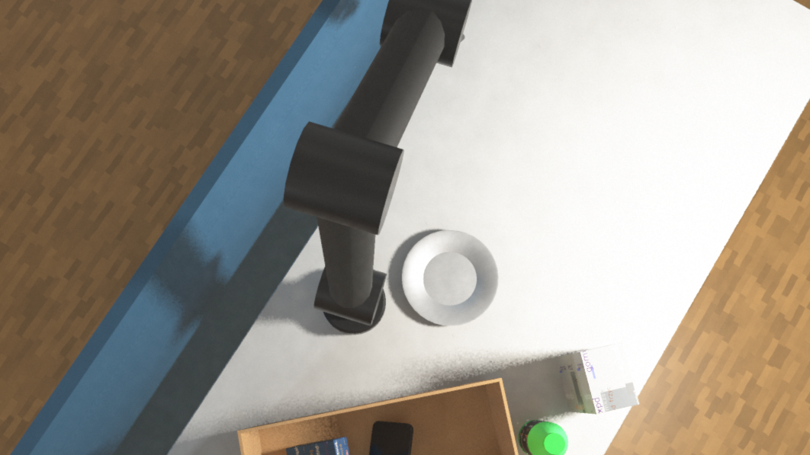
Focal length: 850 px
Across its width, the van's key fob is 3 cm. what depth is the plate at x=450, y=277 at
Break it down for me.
Physical size ≈ 15.7 cm
Edges: (402, 278), (498, 278)
Size in pixels = 498 − 402 = 96 px
Distance = focal length × physical size / size in pixels = 850 × 15.7 / 96 = 139.0 cm
